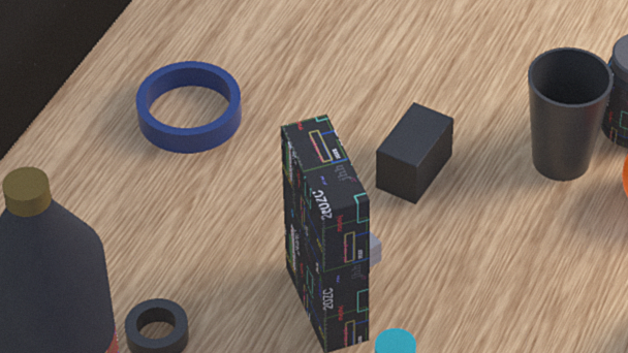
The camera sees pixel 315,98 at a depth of 1.75 meters.
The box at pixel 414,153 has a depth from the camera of 1.63 meters.
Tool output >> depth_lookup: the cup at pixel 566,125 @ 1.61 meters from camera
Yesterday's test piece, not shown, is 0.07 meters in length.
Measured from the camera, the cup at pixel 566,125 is 1.61 meters away.
